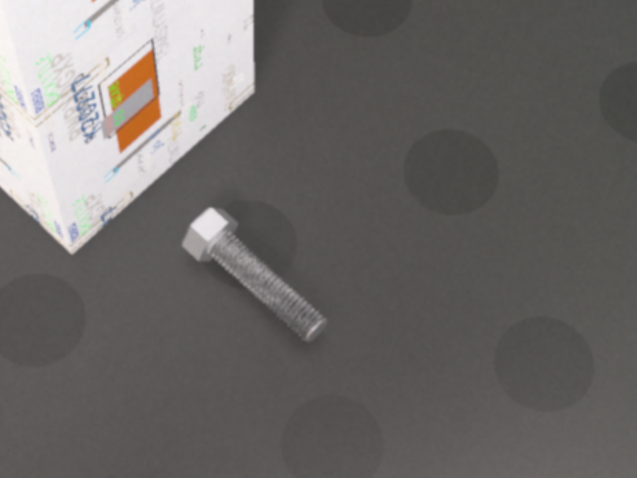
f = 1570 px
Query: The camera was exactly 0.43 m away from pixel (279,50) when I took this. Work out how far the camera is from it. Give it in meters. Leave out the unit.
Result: 0.43
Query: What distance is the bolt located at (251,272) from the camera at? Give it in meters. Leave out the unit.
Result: 0.39
